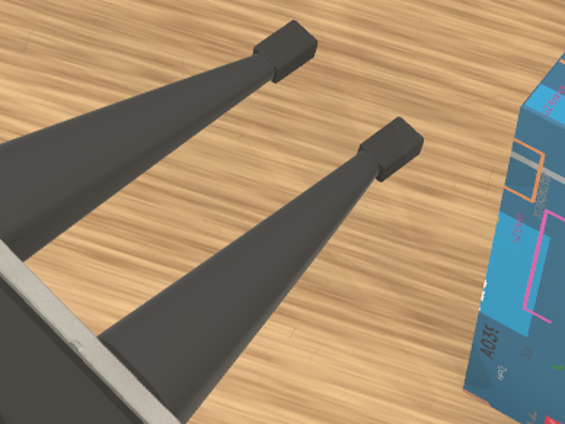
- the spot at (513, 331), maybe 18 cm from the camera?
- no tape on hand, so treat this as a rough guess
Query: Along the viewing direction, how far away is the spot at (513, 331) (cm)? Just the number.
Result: 80
